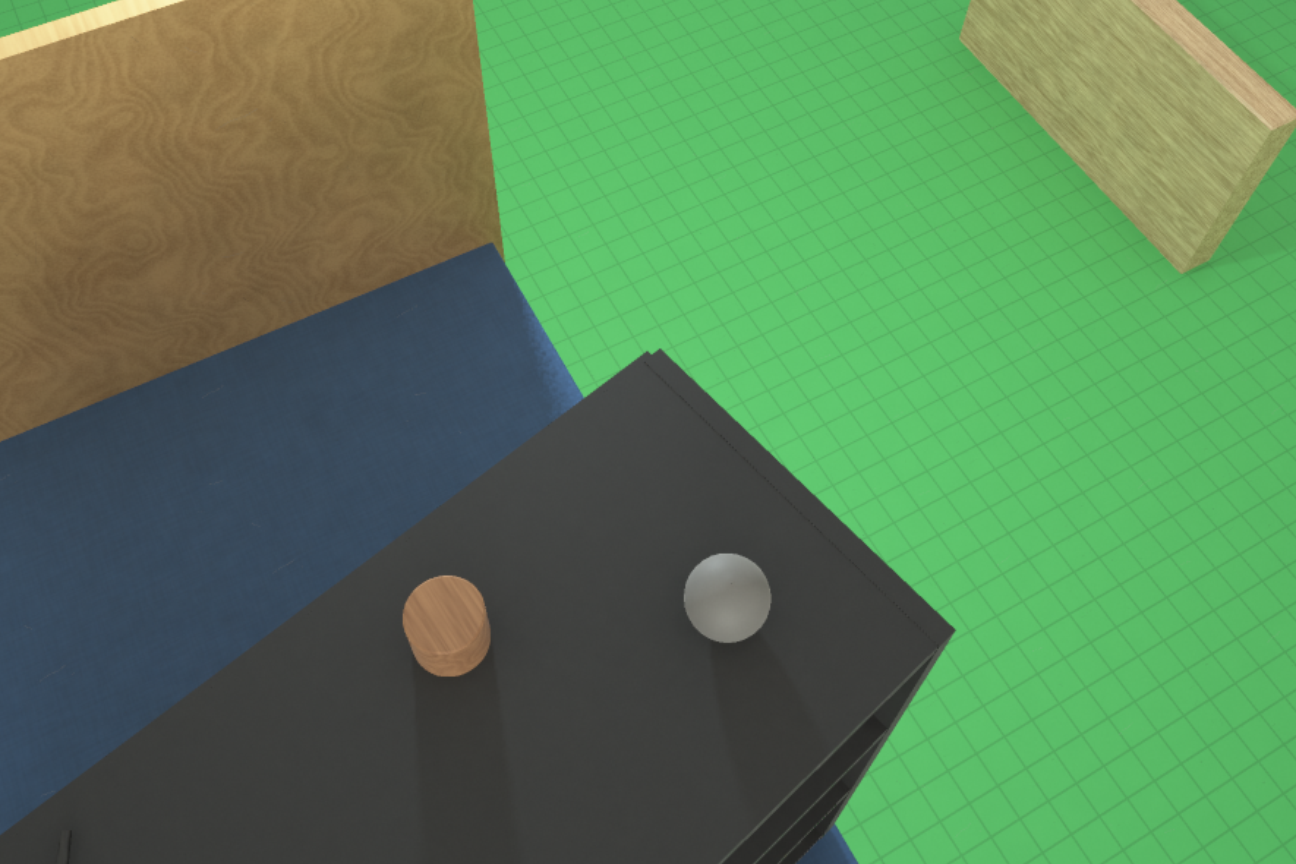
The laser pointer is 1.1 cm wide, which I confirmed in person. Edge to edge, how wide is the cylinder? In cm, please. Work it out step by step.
Depth ≈ 56.1 cm
Edges: (409, 639), (485, 613)
Apparent size = √((485 - 409)² + (639 - 613)²) = 80 px
Focal length ≈ 1270 px
Actual size = depth × apparent size / focal length = 56.1 × 80 / 1270 = 3.5 cm
